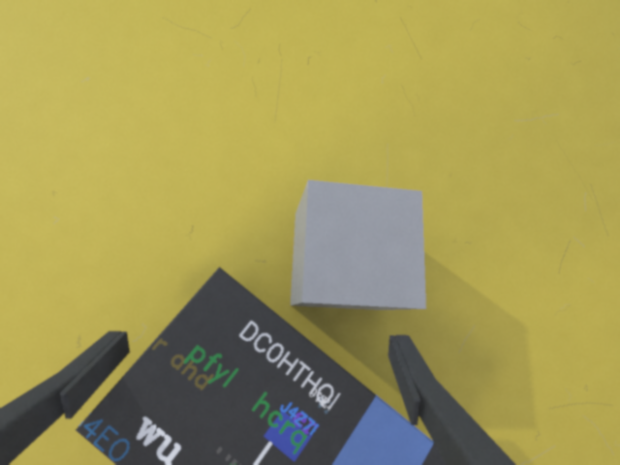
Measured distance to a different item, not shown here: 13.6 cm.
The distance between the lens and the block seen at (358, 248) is 13.3 cm.
